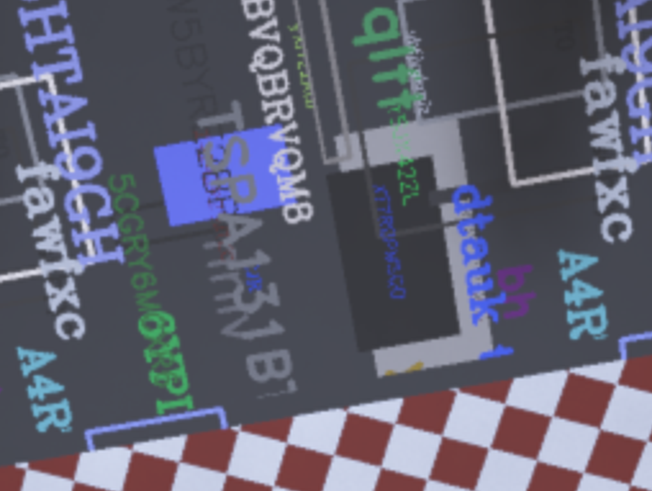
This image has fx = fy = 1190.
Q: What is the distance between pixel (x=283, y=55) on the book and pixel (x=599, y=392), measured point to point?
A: 8.4 cm.
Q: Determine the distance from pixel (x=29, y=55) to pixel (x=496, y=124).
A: 7.4 cm.
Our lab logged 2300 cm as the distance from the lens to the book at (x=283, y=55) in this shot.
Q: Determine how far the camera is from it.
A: 2300 cm can't be right. It looks like about 18.5 cm.
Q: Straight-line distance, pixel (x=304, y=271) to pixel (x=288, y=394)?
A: 2.2 cm.
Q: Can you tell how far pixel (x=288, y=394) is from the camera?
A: 20.1 cm.
